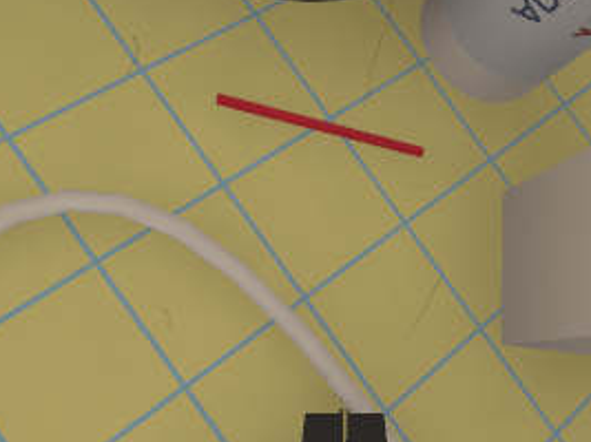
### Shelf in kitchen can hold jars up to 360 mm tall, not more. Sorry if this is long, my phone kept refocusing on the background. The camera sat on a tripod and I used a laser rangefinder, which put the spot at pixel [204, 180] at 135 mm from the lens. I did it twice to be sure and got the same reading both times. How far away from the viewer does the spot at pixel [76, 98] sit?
That's 133 mm.

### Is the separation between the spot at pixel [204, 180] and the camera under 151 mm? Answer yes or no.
yes

